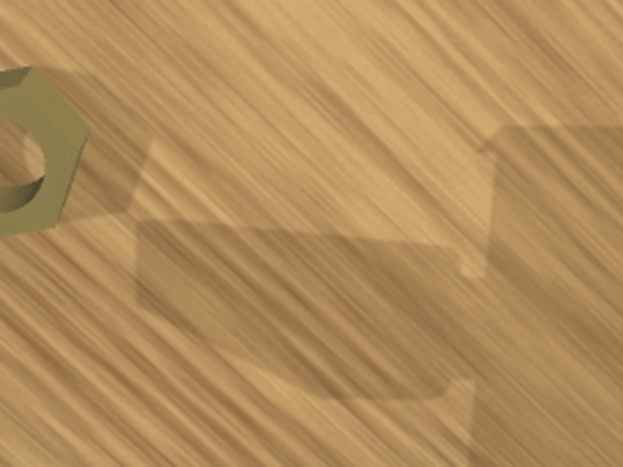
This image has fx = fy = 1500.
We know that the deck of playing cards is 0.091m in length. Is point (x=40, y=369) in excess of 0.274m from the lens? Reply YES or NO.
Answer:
NO
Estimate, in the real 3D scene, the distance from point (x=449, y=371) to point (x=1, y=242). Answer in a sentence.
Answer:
The distance is about 0.064m.
